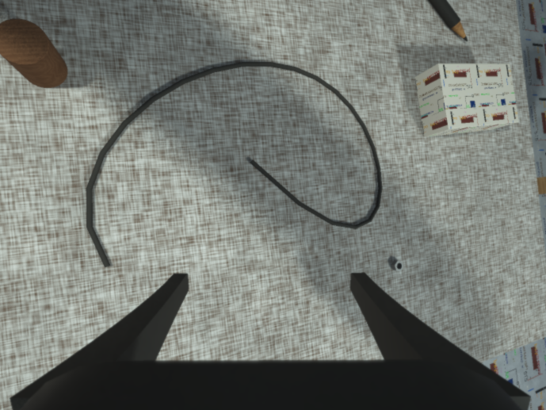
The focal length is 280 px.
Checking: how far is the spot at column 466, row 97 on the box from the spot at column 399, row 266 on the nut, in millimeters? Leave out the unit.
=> 237
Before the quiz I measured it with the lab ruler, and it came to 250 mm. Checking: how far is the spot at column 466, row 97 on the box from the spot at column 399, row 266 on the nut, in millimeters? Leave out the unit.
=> 250
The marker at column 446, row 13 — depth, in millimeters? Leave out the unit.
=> 432
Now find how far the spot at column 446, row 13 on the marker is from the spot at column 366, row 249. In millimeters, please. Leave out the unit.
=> 376
